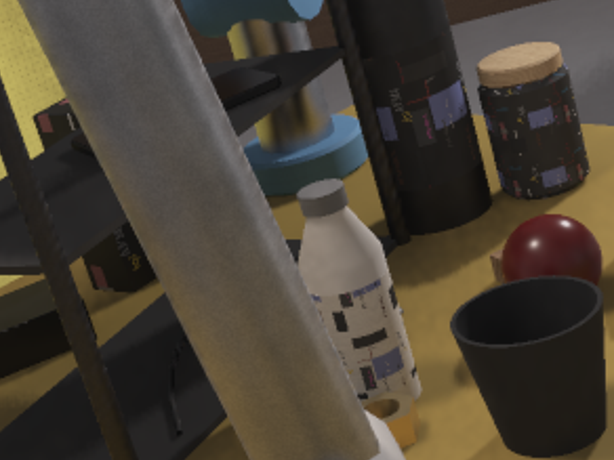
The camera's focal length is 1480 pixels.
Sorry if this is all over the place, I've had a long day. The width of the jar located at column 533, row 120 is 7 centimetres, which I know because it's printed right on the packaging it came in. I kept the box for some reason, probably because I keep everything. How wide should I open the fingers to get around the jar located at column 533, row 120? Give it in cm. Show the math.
Actual size ≈ 7.0 cm (given)
There's nothing to calculate: the width is 7.0 cm.
